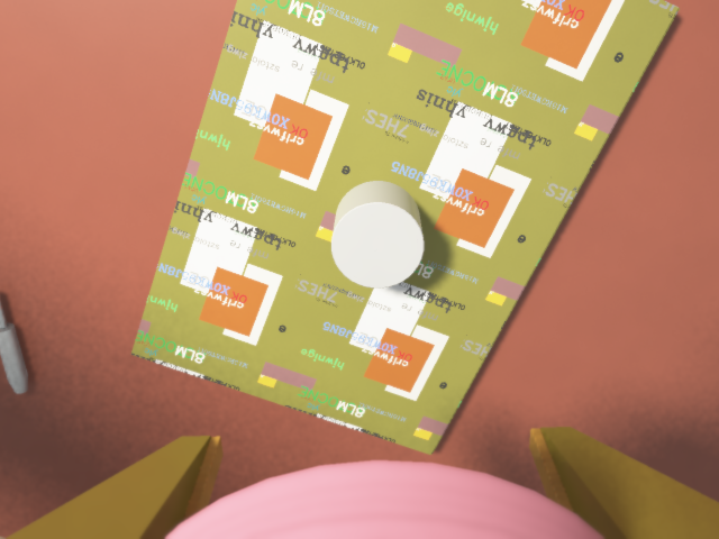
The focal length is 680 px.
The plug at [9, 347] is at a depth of 12.3 in.
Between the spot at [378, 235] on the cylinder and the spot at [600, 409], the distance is 6.1 in.
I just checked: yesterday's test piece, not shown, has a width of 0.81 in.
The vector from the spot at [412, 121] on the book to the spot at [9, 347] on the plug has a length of 8.2 in.
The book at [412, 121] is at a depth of 10.4 in.
